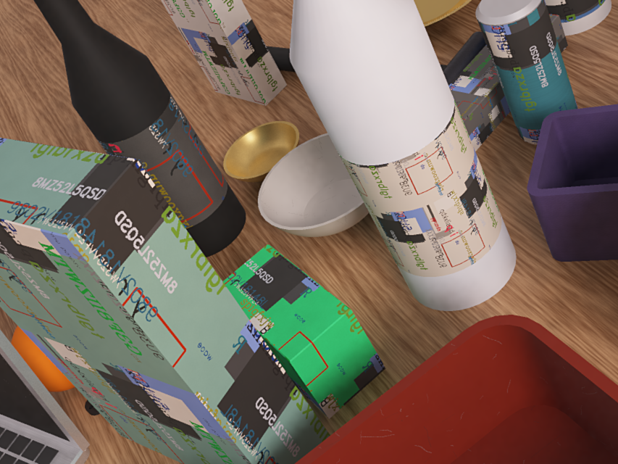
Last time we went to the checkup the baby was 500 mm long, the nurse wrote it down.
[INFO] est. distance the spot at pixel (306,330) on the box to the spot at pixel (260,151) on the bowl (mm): 343
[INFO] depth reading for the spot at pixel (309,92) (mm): 641
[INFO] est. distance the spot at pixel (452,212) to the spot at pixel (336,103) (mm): 123
